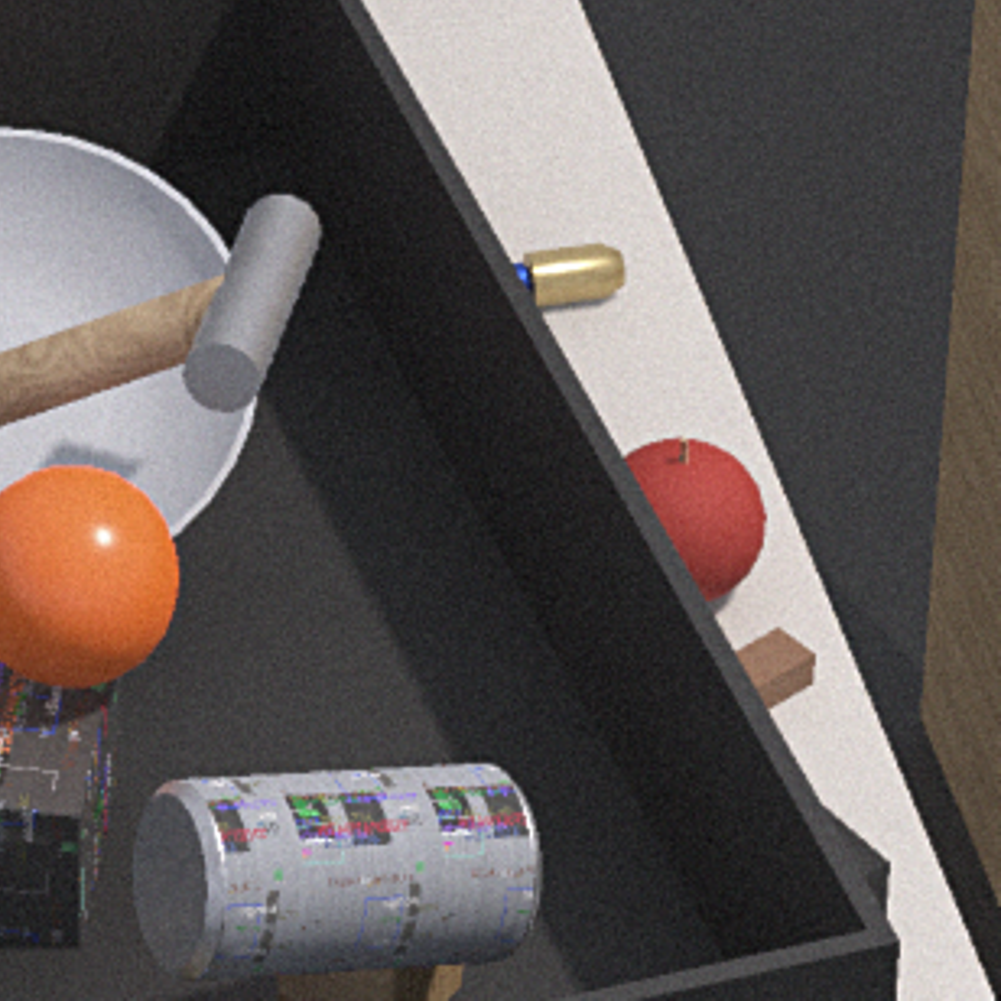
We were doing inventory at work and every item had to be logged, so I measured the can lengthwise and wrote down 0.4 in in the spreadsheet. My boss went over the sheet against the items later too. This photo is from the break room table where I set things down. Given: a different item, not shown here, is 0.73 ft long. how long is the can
It looks closer to 0.4 ft, so I'd double-check that 0.4 in.

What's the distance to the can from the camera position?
About 10.1 ft.

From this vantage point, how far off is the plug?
I'd estimate 11.3 ft.

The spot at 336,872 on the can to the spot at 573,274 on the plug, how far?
Approximately 1.5 ft.

